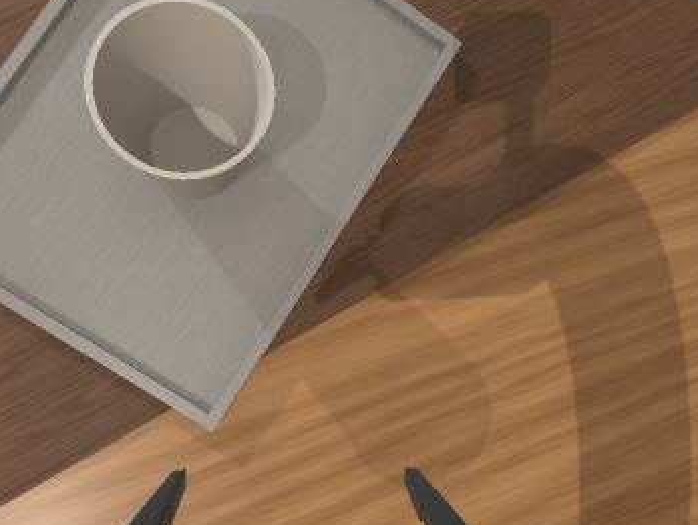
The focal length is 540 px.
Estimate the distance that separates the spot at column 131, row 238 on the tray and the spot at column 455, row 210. approx. 0.198 metres
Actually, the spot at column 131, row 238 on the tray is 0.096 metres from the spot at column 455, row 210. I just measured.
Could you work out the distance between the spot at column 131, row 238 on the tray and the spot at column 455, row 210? 0.096 metres
